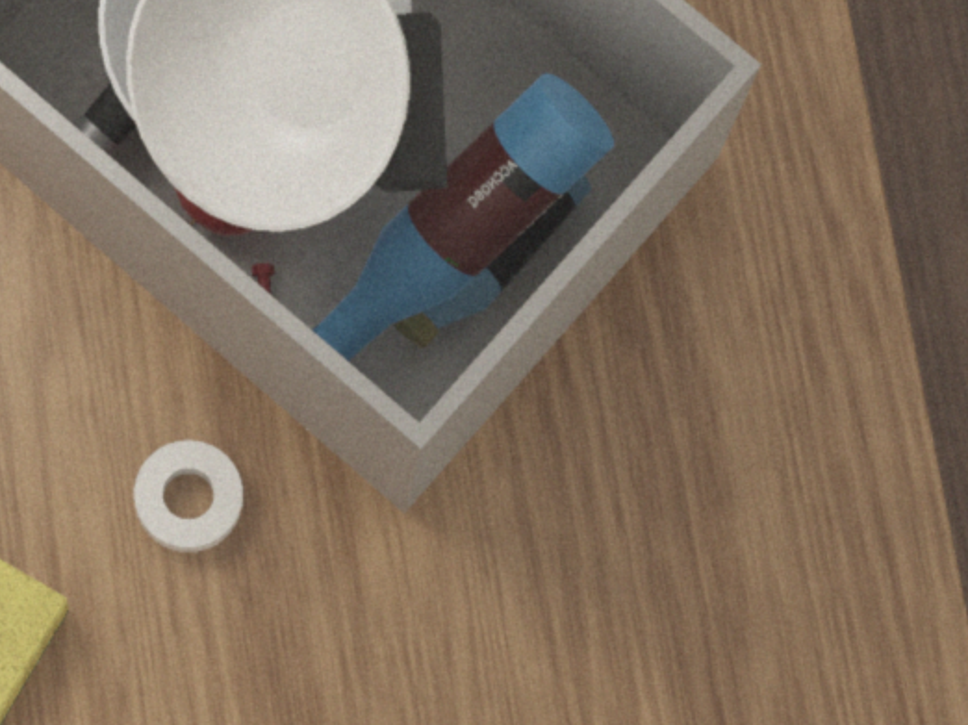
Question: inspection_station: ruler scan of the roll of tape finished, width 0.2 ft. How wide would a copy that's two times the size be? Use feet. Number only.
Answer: 0.4

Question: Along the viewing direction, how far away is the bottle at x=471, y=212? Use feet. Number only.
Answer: 8

